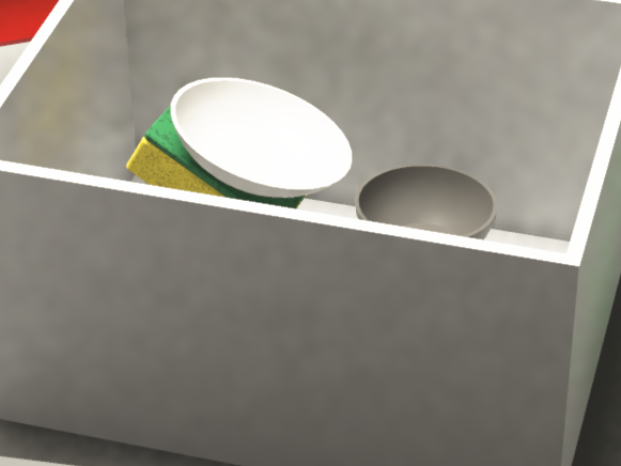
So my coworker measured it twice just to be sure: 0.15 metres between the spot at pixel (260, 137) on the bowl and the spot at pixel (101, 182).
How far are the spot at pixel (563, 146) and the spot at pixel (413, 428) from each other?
0.24 metres
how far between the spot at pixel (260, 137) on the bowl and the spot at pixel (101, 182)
0.15 metres
